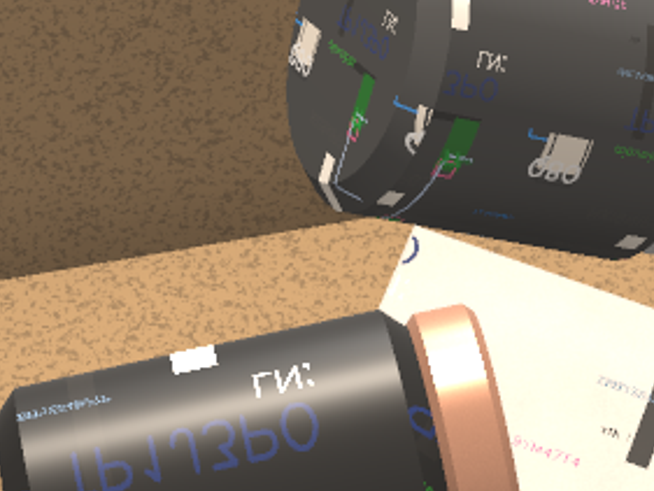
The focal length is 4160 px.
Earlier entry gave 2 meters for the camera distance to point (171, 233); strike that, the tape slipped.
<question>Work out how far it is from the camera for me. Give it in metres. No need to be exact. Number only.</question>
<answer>1.16</answer>
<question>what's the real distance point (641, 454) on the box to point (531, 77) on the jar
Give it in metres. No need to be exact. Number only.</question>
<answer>0.09</answer>
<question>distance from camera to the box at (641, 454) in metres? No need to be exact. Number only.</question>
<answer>0.95</answer>
